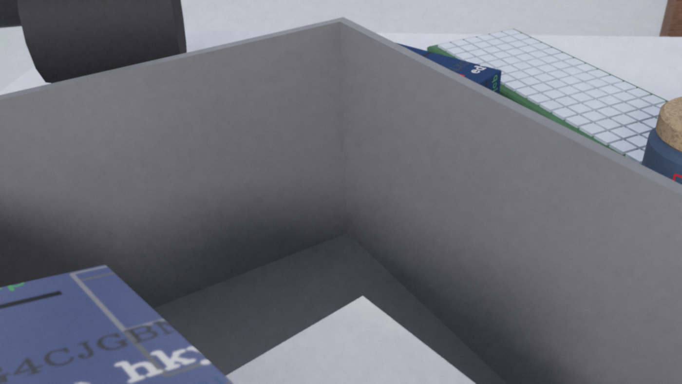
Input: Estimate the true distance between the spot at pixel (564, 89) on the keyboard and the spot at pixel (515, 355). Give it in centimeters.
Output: 39.8 centimetres
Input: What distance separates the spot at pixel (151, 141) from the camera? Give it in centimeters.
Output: 39.2 centimetres
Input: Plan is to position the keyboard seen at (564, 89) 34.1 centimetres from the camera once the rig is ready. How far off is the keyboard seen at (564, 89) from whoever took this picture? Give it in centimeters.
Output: 68.7 centimetres
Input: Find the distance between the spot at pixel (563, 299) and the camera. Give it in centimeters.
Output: 31.9 centimetres
